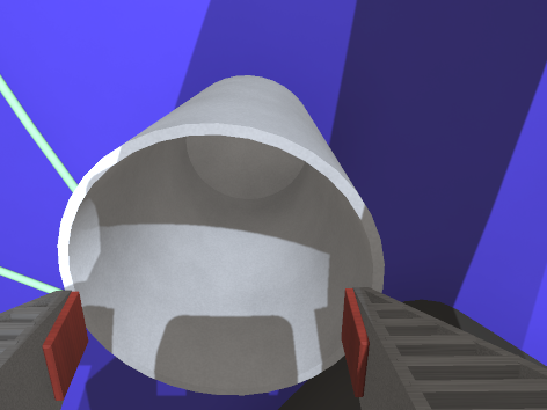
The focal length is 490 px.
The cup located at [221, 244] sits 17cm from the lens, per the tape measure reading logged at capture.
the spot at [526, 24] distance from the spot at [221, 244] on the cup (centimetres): 13
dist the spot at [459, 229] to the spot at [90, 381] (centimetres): 19
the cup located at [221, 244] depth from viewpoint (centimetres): 17
